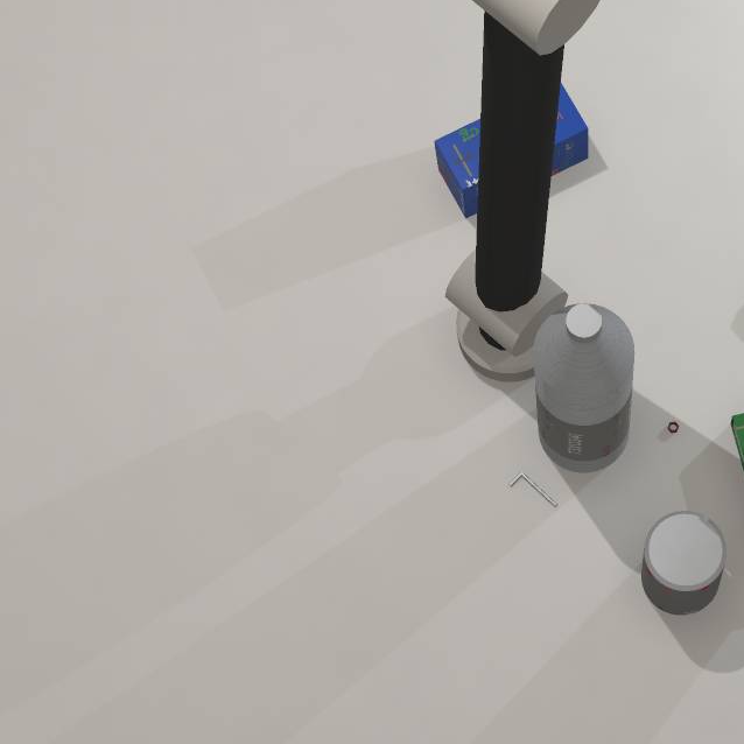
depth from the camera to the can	1.99m
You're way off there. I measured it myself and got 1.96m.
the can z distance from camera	1.96m
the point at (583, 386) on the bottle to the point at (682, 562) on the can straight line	0.2m
